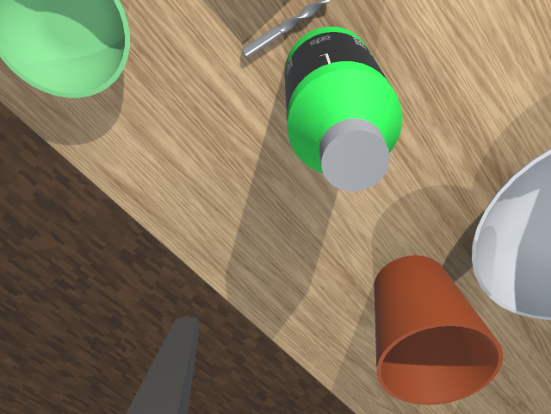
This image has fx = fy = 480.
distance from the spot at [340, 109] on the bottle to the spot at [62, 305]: 53 inches.
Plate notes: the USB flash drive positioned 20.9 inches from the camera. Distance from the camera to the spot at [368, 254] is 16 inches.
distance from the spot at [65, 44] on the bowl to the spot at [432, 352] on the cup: 14.4 inches.
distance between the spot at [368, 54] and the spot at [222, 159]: 5.4 inches.
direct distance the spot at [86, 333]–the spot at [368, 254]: 49.9 inches.
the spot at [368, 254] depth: 16 inches.
